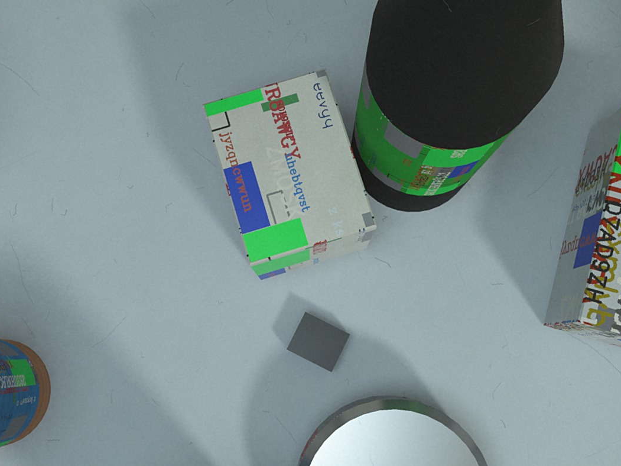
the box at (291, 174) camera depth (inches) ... 11.9
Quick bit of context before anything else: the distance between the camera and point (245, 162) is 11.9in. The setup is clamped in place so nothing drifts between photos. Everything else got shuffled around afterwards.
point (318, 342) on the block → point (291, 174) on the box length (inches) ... 3.4
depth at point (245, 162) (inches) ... 11.9
